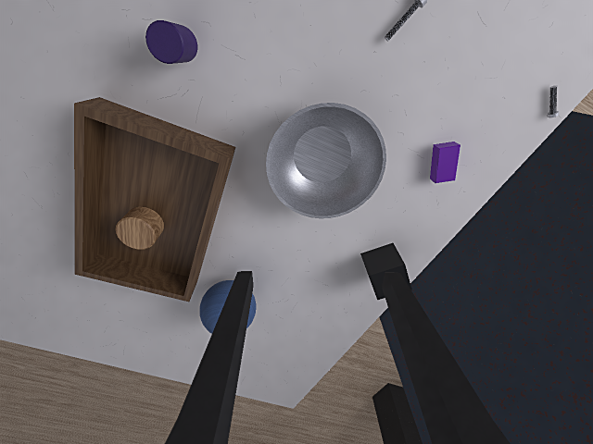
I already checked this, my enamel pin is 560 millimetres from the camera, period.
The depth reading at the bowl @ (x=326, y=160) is 282 millimetres.
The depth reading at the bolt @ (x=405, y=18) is 221 millimetres.
